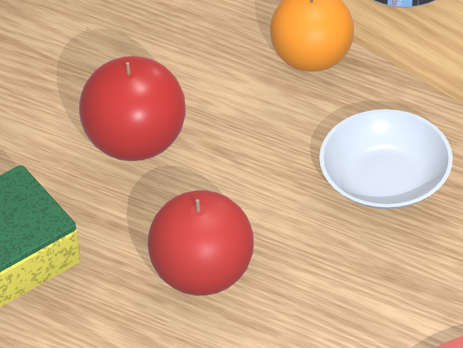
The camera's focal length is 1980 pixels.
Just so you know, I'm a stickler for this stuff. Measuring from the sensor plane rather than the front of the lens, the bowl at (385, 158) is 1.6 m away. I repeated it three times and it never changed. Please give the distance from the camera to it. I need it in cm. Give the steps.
Depth ≈ 160.0 cm (as stated)
No estimate is needed, so the answer is 160.0 cm.
